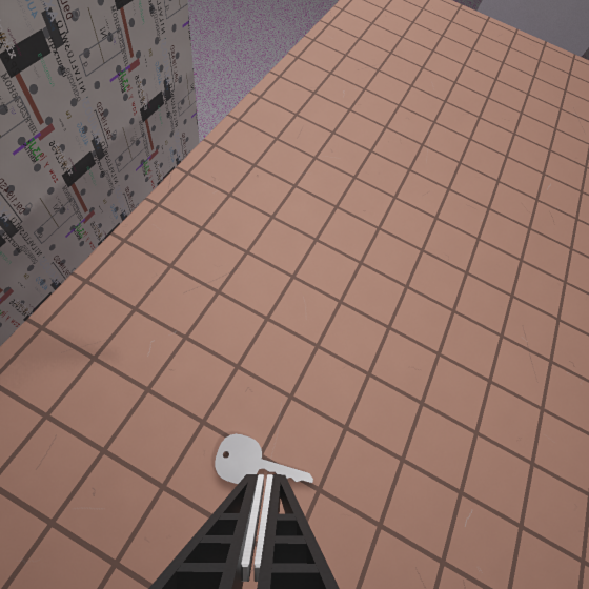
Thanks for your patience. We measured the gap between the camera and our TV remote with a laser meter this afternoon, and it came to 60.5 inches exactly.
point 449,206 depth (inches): 14.1
